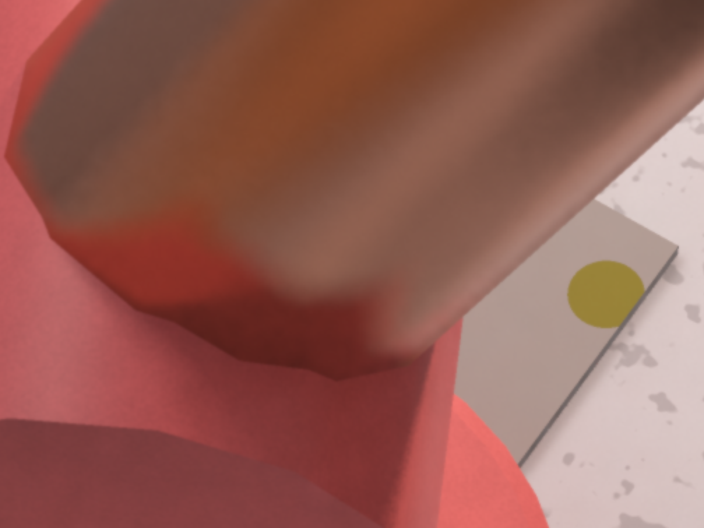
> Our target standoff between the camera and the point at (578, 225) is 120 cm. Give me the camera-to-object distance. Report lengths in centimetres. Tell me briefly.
Depth: 122.3 cm.
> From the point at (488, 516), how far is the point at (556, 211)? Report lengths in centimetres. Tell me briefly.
It's about 21.5 cm.
